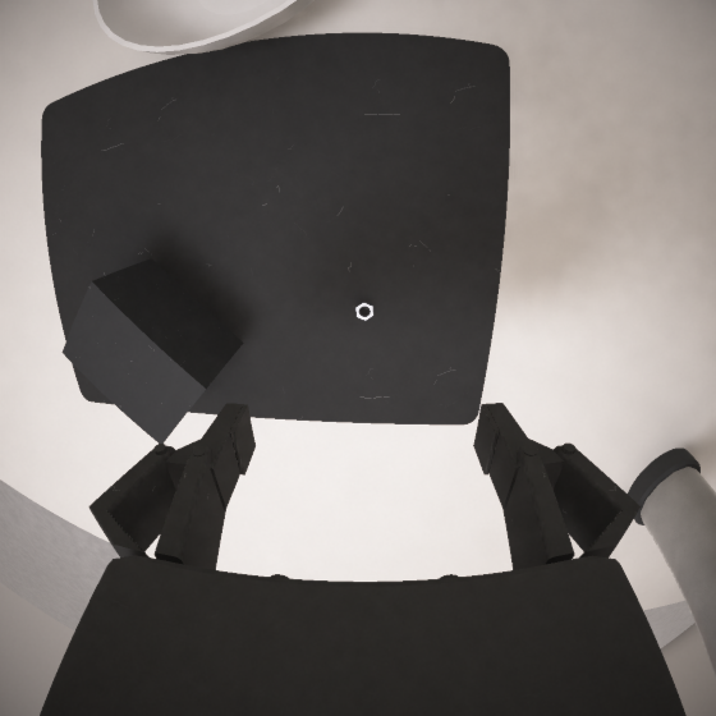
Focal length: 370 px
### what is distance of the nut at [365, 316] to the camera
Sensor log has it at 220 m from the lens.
I think there's been a mix-up: it looks like 218 mm, not 220 m.

